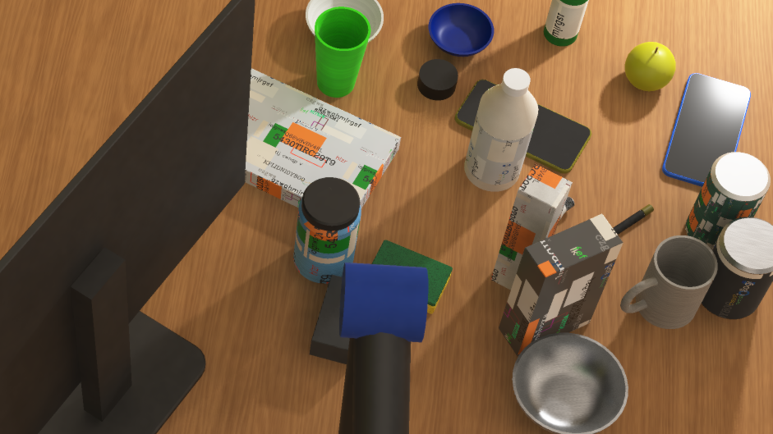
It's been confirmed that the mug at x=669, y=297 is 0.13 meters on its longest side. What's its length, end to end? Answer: It's 0.13 meters long.
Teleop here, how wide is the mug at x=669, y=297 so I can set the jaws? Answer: 0.08 meters wide.
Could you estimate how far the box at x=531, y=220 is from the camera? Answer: The camera is 2.25 meters from the box at x=531, y=220.
